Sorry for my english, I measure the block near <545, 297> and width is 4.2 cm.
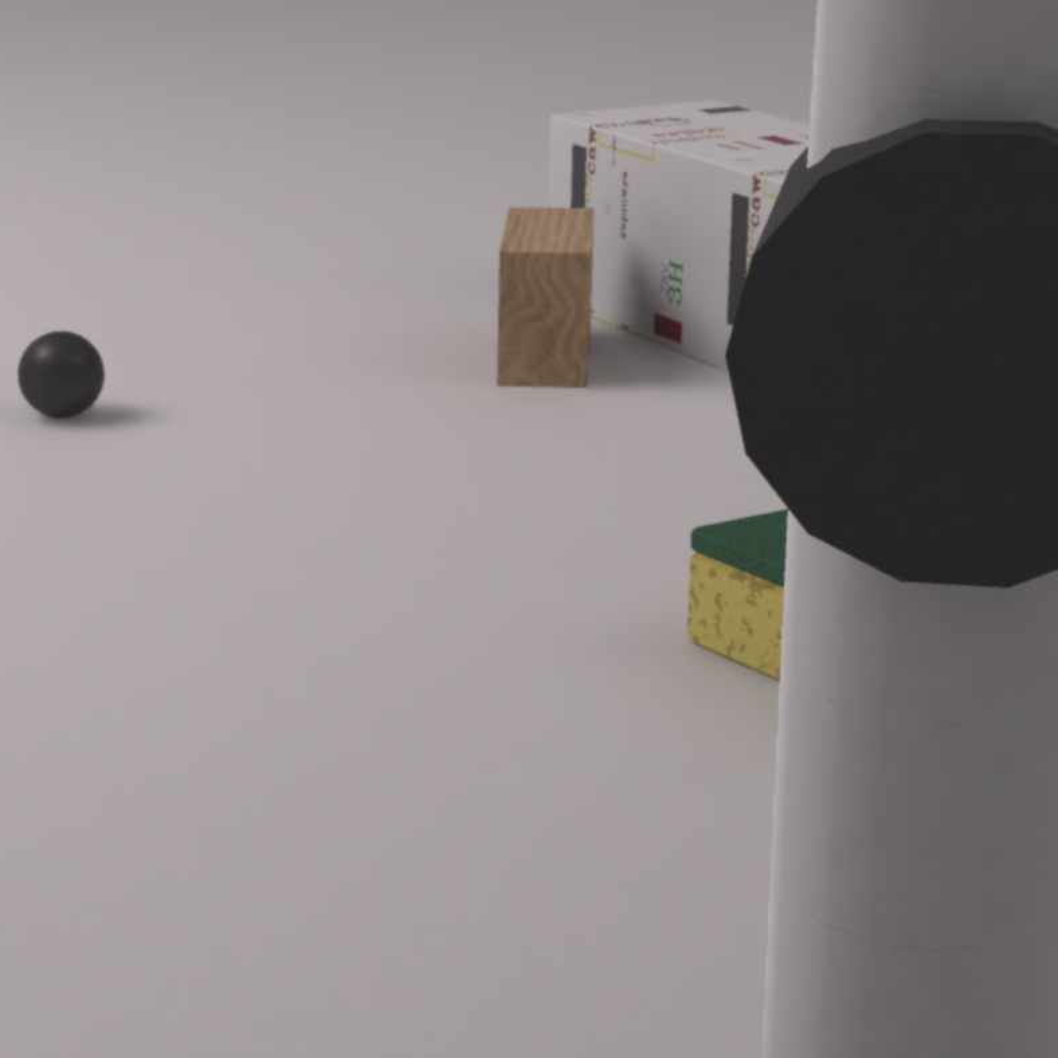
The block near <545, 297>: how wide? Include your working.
Actual span = 4.2 cm (given)
So the width is 4.2 cm.
